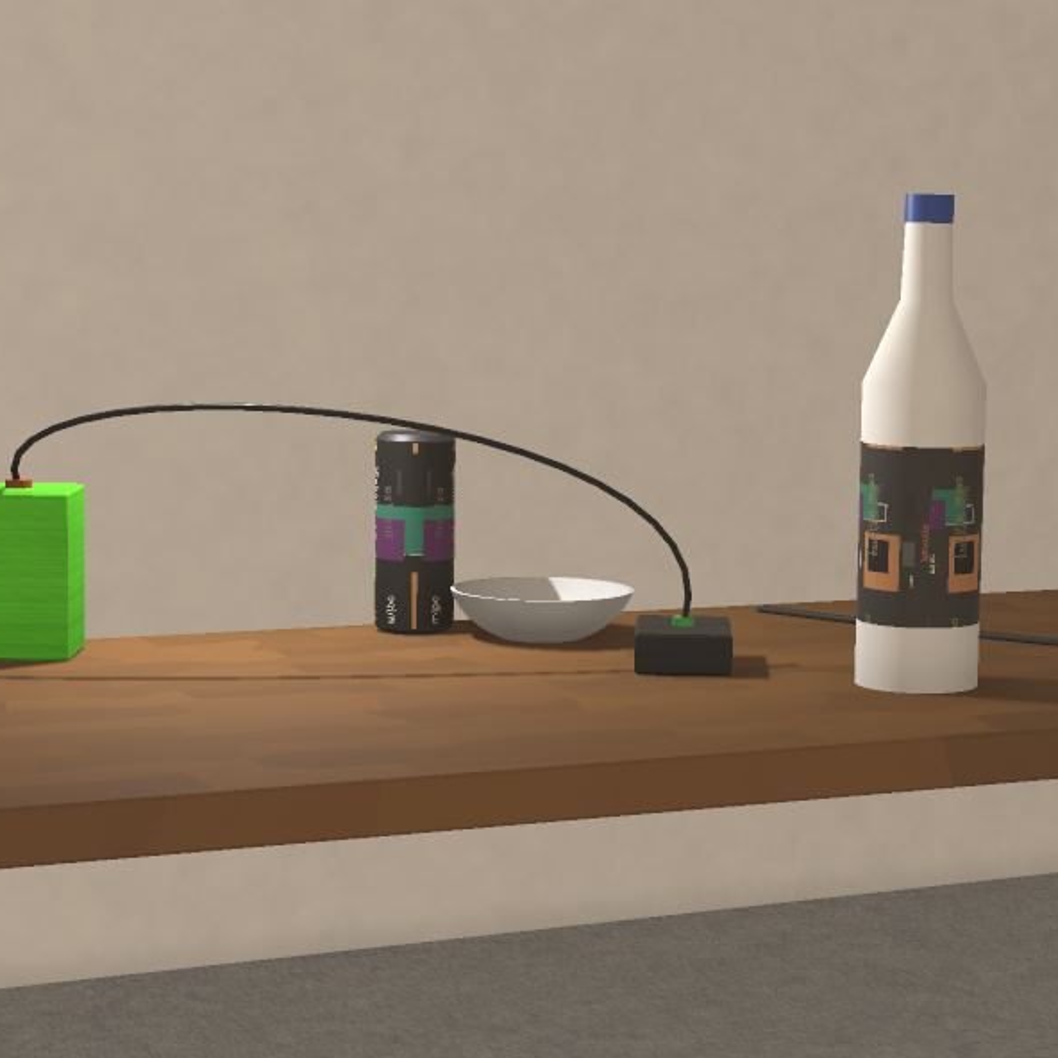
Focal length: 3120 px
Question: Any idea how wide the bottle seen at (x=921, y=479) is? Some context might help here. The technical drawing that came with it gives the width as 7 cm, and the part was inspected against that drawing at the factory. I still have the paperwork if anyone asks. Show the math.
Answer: Physical size ≈ 7.0 cm, as given
So the width is 7.0 cm.
